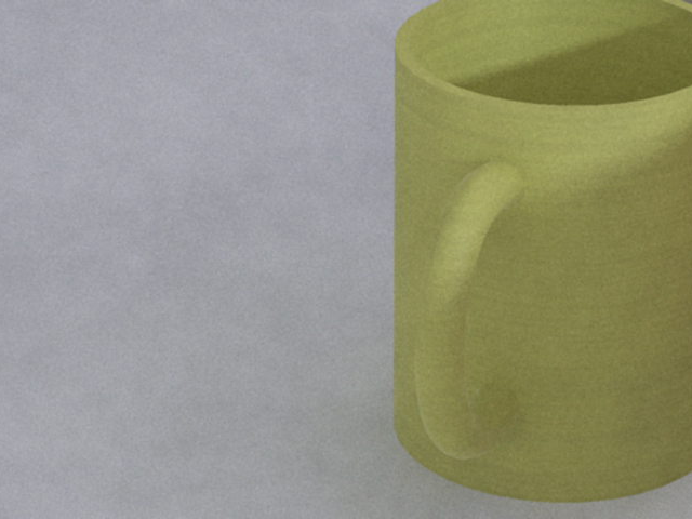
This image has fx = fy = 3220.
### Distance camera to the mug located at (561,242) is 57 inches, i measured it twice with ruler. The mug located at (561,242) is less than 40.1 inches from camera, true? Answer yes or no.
No

